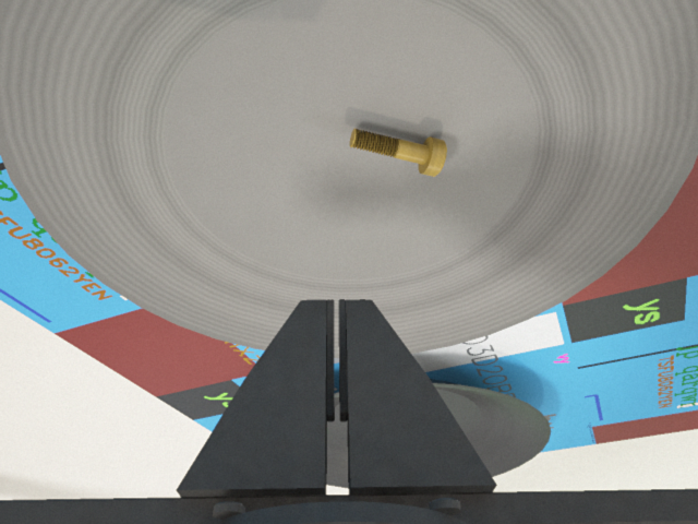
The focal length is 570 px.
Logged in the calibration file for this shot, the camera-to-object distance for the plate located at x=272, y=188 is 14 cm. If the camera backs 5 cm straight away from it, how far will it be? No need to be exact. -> Going by the figure you gave, it's 19 cm.
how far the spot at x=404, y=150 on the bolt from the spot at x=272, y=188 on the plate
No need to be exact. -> Straight line: 4 cm.
